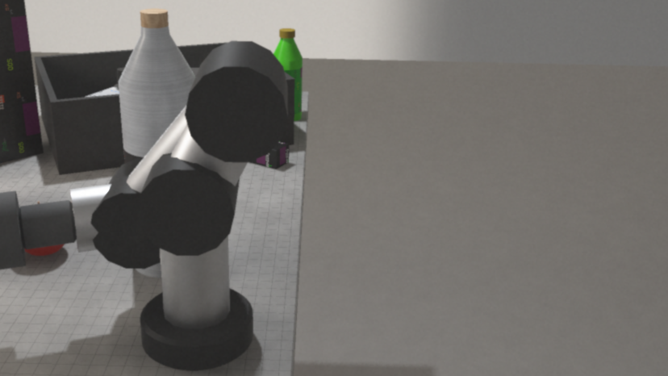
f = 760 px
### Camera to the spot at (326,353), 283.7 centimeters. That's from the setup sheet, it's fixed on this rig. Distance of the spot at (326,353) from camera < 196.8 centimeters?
No

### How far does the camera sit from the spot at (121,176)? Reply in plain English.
That's 97 centimeters.

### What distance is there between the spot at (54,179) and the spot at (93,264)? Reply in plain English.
It comes to 35.4 centimeters.

